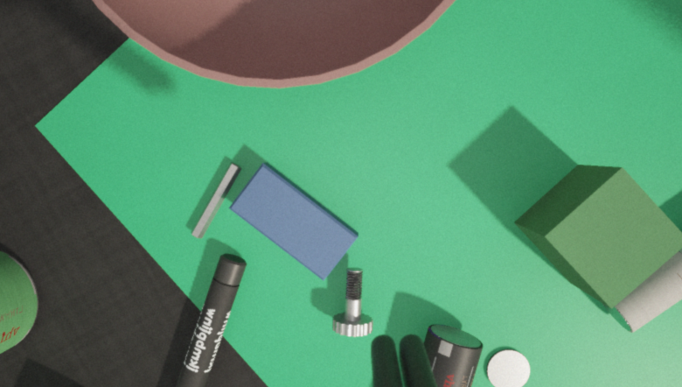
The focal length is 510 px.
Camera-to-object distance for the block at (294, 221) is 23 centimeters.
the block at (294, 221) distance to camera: 23 centimeters
